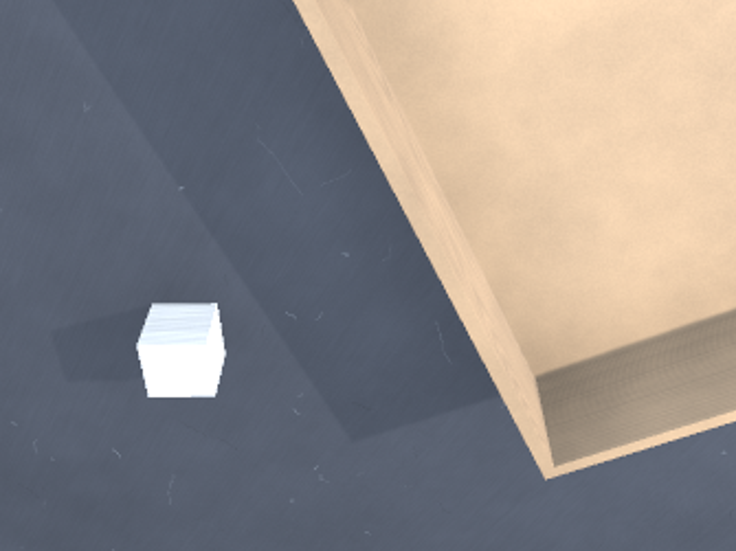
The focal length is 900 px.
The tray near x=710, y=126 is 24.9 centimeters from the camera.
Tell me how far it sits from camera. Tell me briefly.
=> Along the camera's viewing axis, the tray near x=710, y=126 is 24.9 centimeters out.
